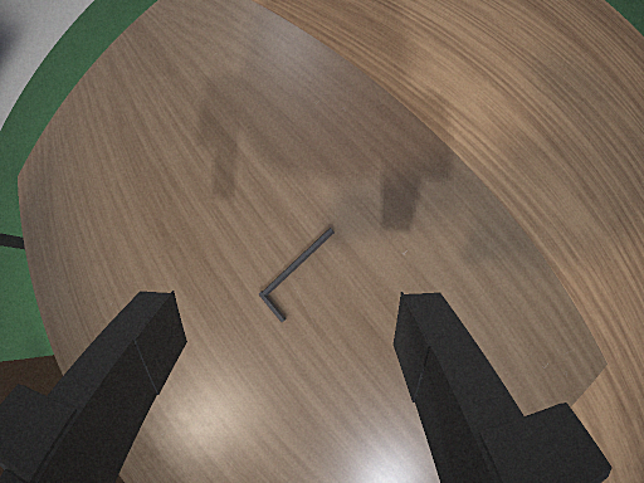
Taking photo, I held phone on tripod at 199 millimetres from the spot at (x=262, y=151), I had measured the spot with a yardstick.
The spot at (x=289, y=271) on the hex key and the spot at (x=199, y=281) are 69 millimetres apart.
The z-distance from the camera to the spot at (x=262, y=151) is 199 millimetres.
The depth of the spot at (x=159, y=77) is 238 millimetres.
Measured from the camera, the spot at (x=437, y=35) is 186 millimetres away.
